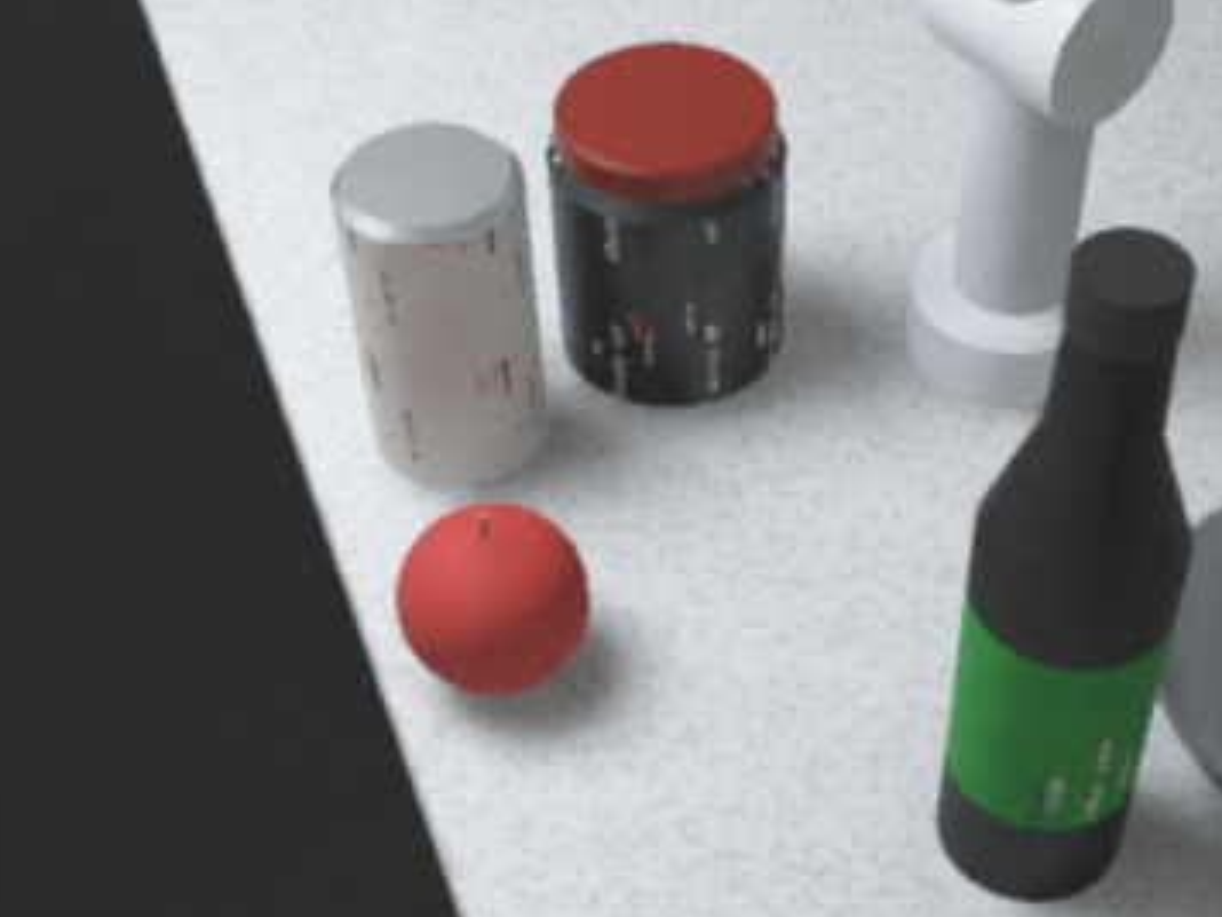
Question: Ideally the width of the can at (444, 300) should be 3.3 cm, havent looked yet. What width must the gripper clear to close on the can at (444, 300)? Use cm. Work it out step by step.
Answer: Distance from the camera ≈ 70.8 cm
Edges: (352, 314), (533, 297)
Apparent size = √((533 - 352)² + (314 - 297)²) = 182 px
Focal length ≈ 2040 px
Physical size = distance from the camera × apparent size / focal length = 70.8 × 182 / 2040 = 6.3 cm
